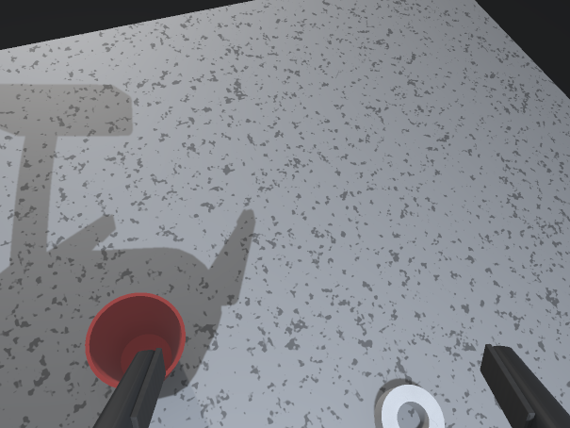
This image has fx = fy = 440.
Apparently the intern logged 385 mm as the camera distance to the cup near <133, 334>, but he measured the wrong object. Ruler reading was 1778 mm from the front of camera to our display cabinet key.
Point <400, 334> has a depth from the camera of 473 mm.
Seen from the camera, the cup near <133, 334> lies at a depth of 409 mm.
